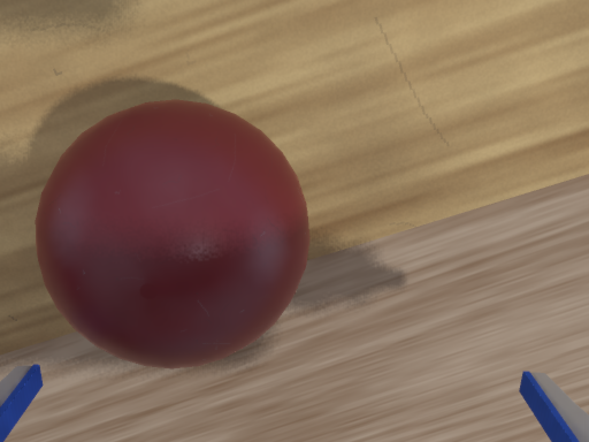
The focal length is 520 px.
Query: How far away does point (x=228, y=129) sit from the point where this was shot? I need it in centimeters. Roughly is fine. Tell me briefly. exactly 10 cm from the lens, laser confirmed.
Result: Seen from the camera, point (x=228, y=129) lies at a depth of 10 cm.
